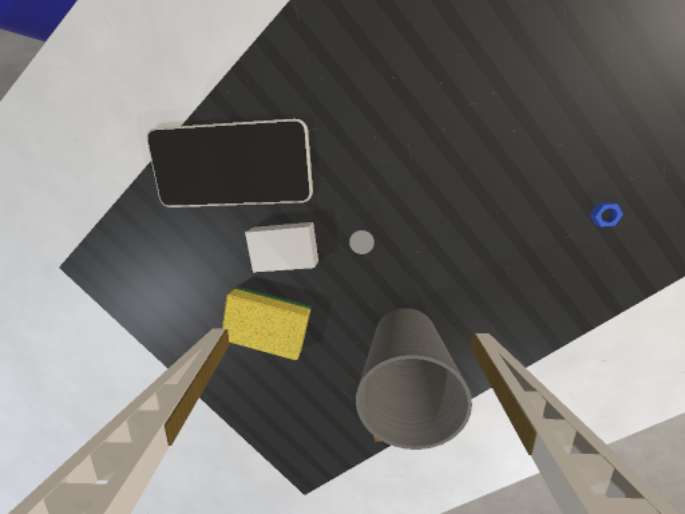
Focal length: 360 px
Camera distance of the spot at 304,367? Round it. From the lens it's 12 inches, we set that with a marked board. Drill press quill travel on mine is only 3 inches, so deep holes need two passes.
12 inches

